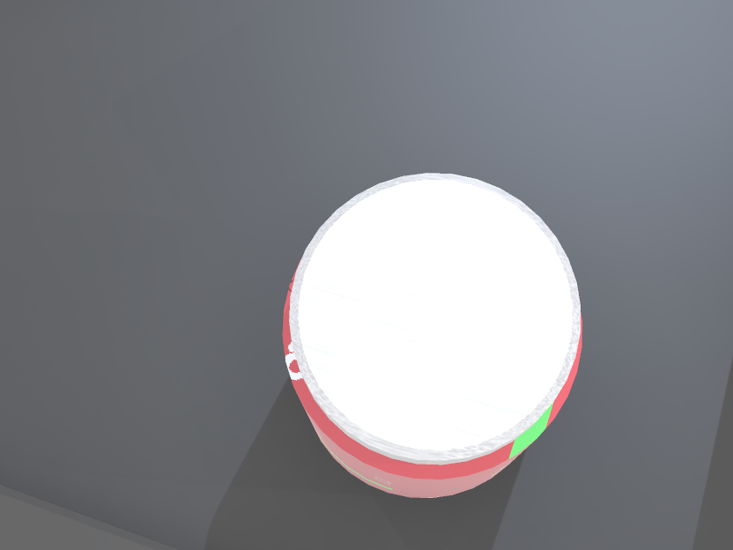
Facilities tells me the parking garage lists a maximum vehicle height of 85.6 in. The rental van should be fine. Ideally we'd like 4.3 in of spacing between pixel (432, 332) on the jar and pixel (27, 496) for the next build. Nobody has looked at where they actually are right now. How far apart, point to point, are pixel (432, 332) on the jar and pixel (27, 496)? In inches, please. 5.6 in.
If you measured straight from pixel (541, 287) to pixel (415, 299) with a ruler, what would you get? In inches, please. 1 in.
